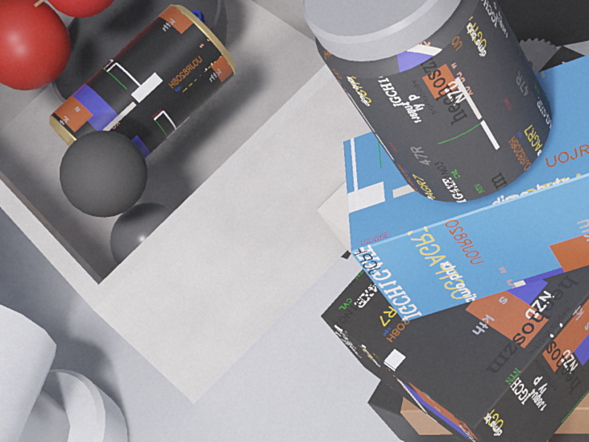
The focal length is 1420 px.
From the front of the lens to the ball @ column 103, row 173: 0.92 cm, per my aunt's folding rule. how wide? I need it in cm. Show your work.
0.92 cm can't be right, so I'll go by the picture.
Distance ≈ 91.6 cm
Opposite edges: (60, 174), (147, 174)
Apparent span = 147 − 60 = 87 px
Physical span = distance × apparent span ÷ focal length = 91.6 × 87 ÷ 1420 = 5.6 cm
